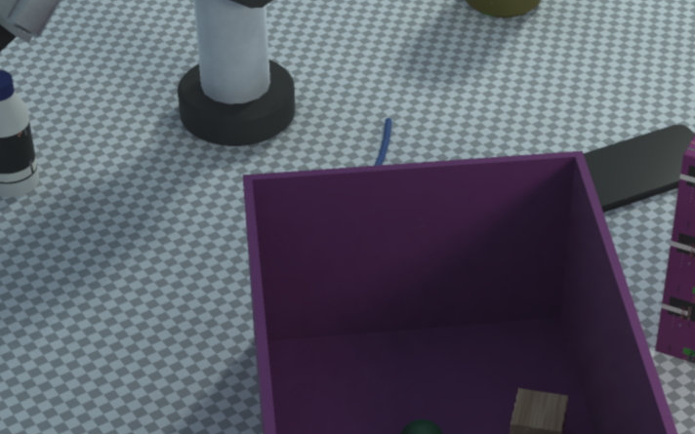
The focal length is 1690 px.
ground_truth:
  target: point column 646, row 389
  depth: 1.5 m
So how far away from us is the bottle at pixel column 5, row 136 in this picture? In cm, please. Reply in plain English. 201.5 centimetres.
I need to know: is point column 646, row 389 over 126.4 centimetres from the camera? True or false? true
